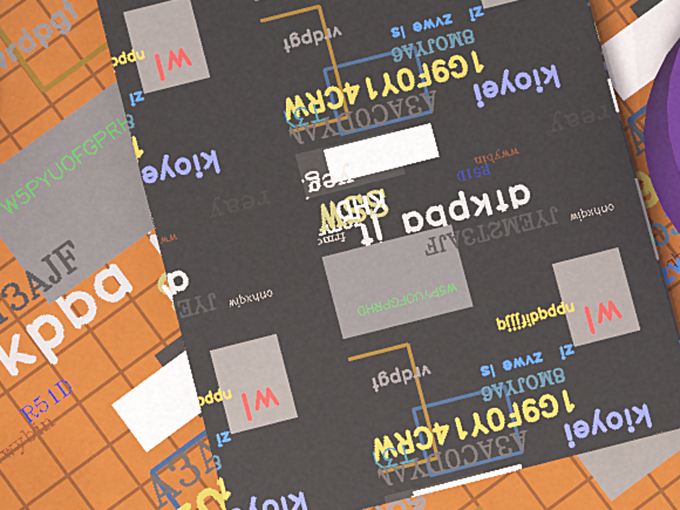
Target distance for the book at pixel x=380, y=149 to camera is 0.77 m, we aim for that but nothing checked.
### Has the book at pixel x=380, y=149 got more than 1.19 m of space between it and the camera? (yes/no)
no

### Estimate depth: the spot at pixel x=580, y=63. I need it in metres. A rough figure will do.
0.97 m

